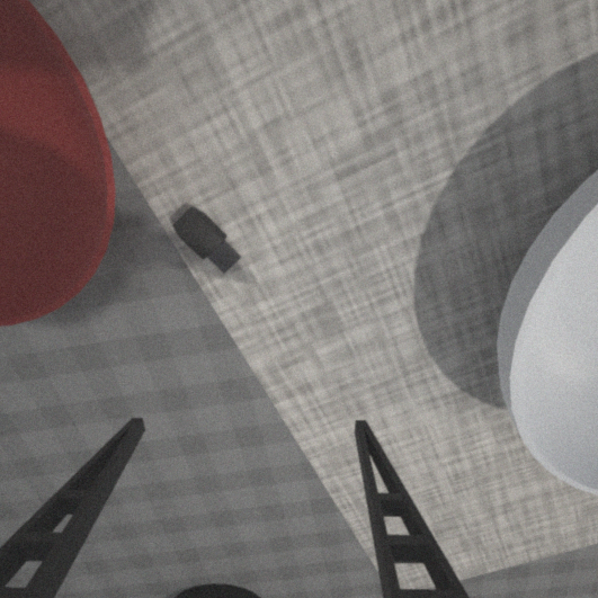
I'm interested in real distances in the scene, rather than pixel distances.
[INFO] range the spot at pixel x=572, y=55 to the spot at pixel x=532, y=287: 106 mm
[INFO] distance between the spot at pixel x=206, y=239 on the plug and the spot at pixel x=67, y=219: 68 mm
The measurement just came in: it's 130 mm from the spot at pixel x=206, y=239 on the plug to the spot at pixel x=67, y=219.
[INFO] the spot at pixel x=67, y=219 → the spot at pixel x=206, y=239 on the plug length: 130 mm
